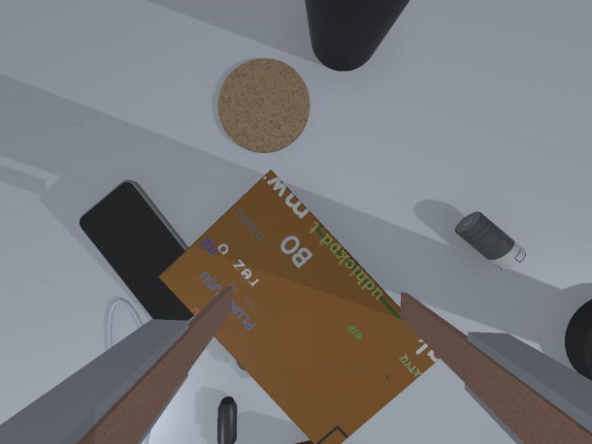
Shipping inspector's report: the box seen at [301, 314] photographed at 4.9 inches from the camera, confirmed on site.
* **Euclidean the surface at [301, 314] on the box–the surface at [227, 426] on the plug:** 4.9 inches
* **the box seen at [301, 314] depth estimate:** 4.9 inches
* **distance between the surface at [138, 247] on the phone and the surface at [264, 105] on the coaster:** 5.4 inches
